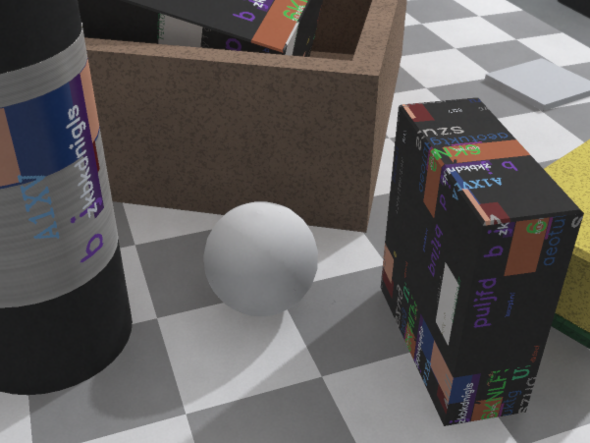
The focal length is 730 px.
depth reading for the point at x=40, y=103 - 193 millimetres
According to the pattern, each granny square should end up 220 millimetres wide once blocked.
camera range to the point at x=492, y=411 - 236 millimetres
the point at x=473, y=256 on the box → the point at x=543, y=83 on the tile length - 277 millimetres
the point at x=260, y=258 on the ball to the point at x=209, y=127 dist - 80 millimetres
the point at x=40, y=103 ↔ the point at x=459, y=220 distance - 118 millimetres
